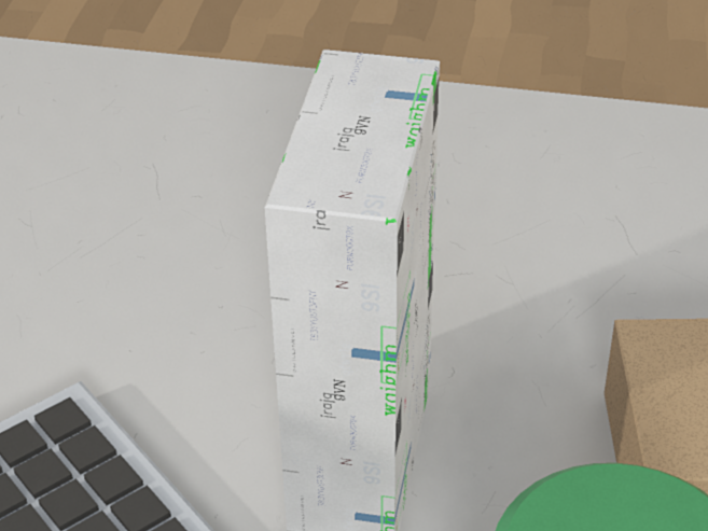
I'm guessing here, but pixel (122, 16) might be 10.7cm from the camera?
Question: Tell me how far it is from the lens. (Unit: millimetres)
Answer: 2098 mm

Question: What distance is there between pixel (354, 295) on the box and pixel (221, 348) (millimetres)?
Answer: 176 mm

